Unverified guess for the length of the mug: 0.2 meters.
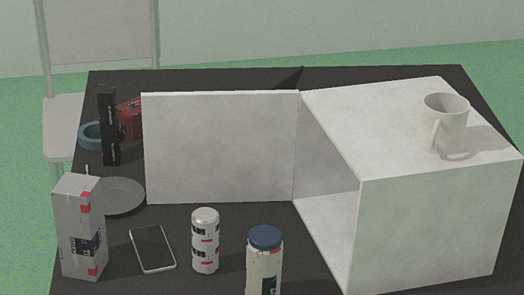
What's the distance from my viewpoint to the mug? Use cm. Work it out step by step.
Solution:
Actual span ~ 11.7 cm
Edge pixels: (436, 153), (448, 93)
Span in the image = sqrt((448 - 436)**2 + (153 - 93)**2) = 61 px
Focal length ~ 780 px
Distance = focal length * actual span / span in the image = 780 * 11.7 / 61 = 149.6 cm
